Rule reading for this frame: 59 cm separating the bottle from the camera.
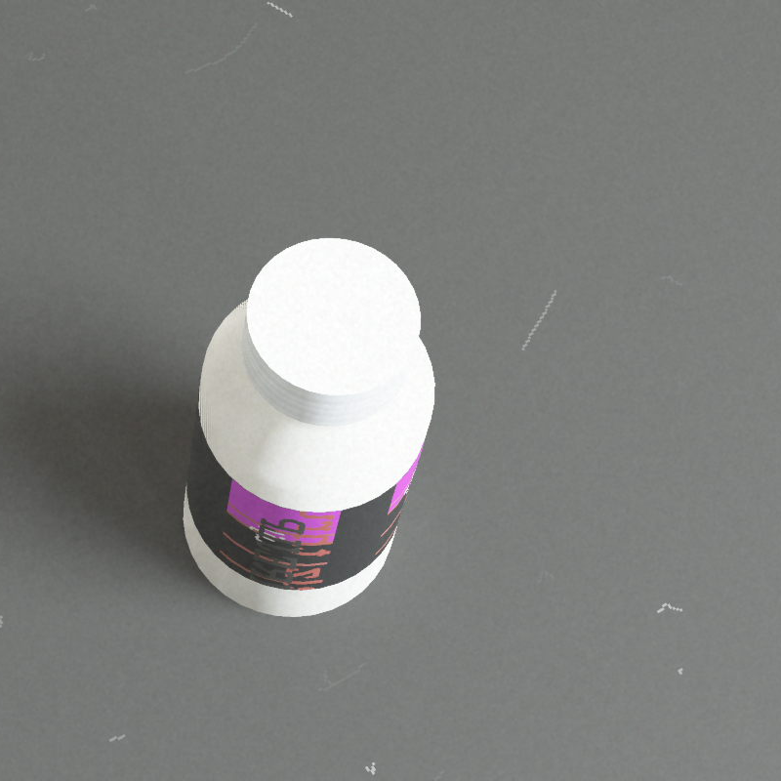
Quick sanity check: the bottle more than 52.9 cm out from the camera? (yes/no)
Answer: Yes
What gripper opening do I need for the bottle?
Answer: 4.7 cm wide.
